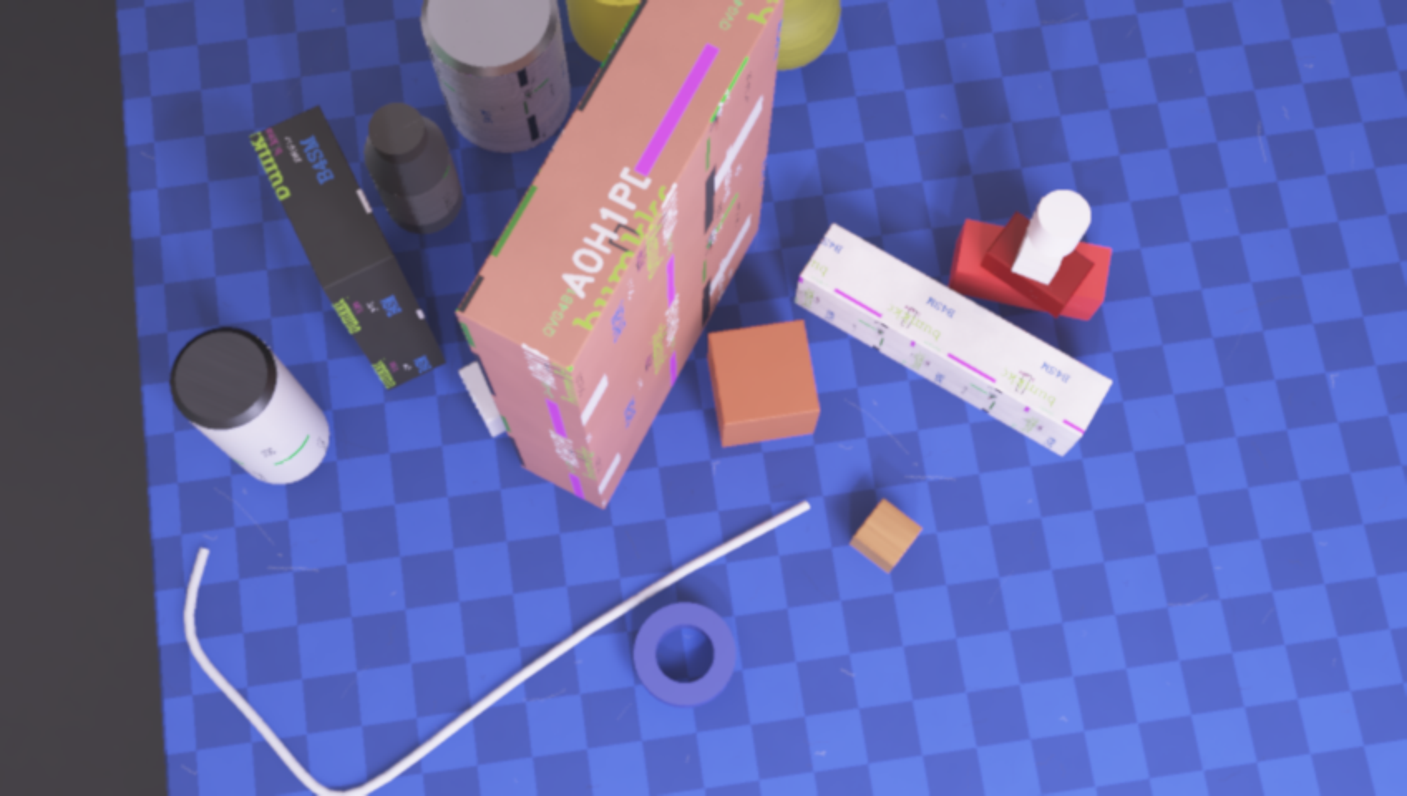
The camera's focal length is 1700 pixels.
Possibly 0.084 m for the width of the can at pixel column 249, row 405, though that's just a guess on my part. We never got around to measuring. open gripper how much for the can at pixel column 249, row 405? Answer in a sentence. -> In reality, the can at pixel column 249, row 405 is 0.05 m wide.
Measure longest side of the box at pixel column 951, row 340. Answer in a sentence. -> The longest visible dimension of the box at pixel column 951, row 340 is 0.175 m.
